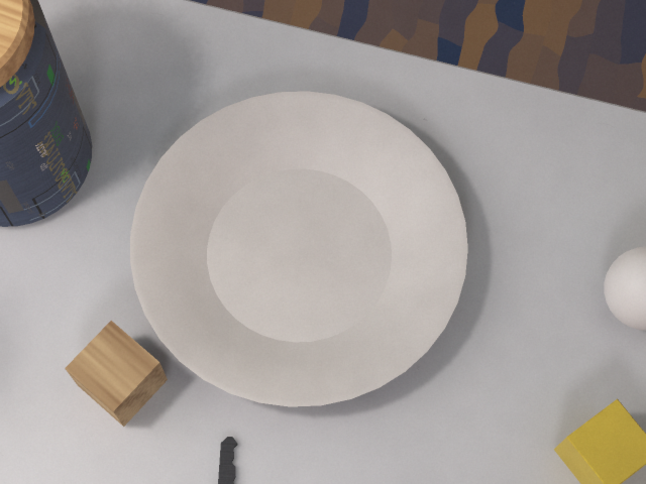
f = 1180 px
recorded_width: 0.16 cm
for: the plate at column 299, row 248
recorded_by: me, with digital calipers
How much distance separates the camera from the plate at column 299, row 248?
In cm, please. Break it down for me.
0.16 cm can't be right, so I'll go by the picture.
Physical span ≈ 16.0 cm
Endpoints: (183, 363), (413, 134)
Span in the image = sqrt((413 - 183)^2 + (363 - 134)^2) = 325 px
Distance from the camera = focal length * physical span / span in the image = 1180 * 16.0 / 325 = 58.1 cm
